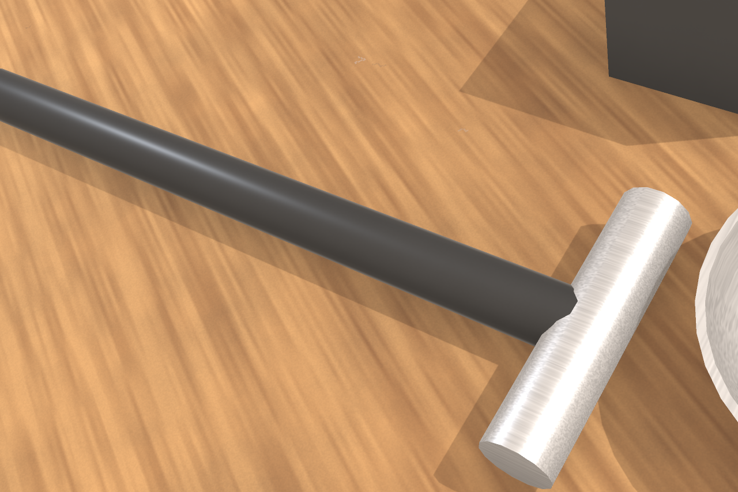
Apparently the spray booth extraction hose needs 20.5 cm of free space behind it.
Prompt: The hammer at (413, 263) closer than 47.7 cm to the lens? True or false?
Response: True.

